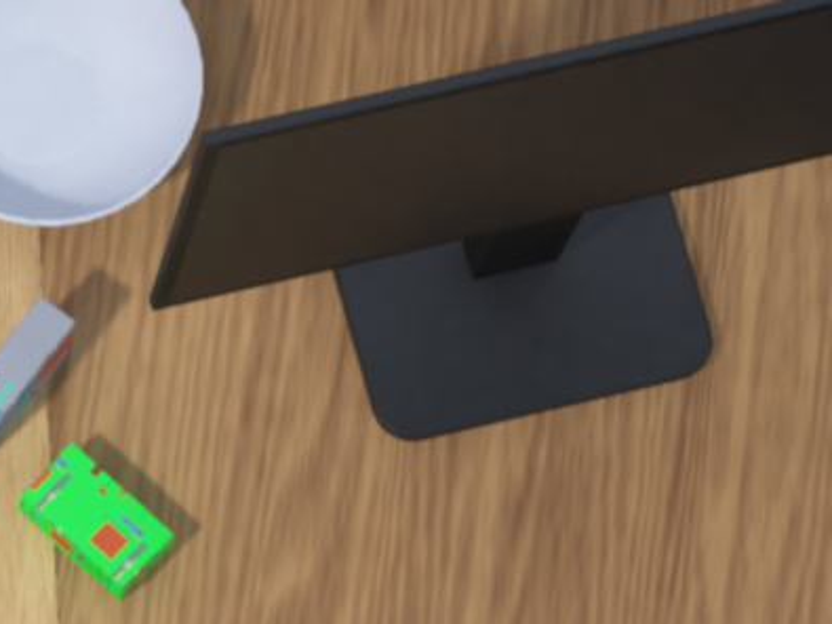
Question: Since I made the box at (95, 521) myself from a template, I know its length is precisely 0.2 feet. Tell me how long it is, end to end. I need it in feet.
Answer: 0.2 feet

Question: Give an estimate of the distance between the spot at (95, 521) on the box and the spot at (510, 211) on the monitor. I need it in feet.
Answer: 0.7 feet

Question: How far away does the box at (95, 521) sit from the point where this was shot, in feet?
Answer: 7.5 feet

